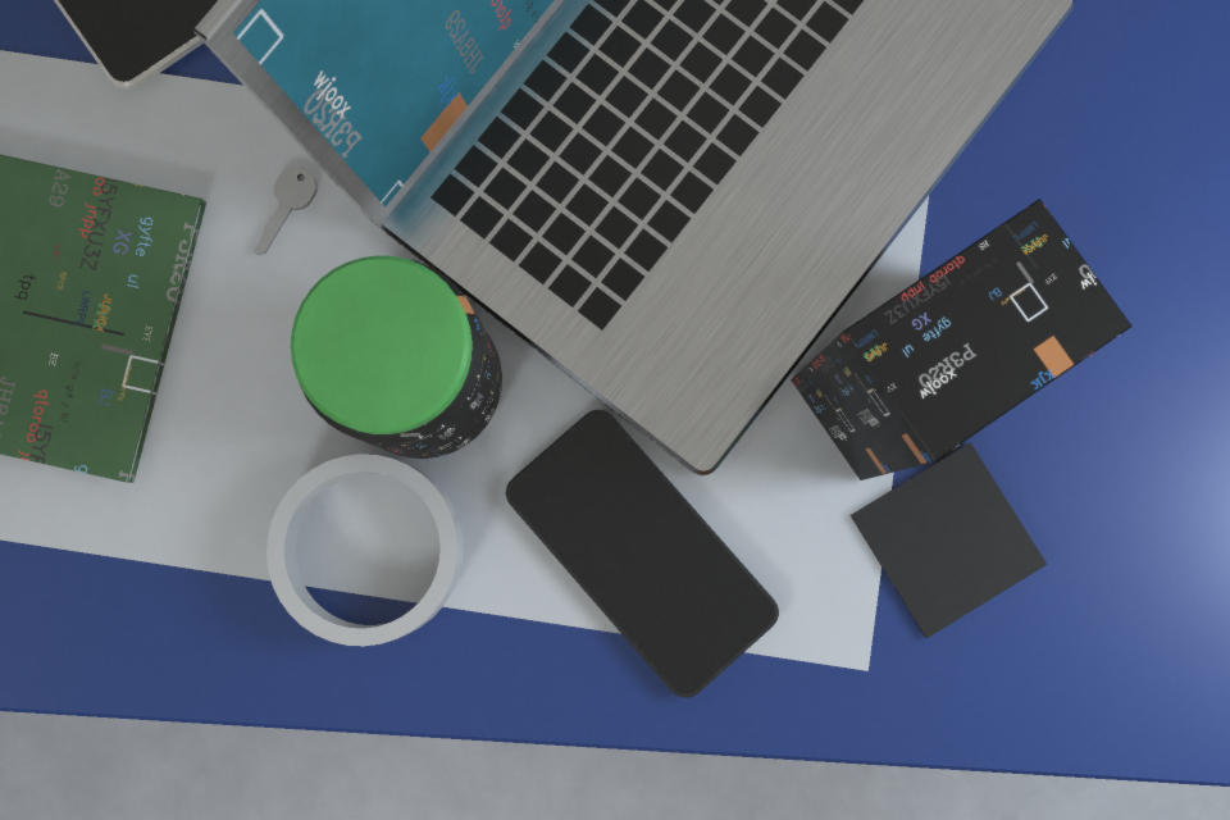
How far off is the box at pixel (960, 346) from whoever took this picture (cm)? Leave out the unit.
50.9
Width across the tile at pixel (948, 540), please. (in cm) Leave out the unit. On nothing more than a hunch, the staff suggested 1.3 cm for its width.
7.1
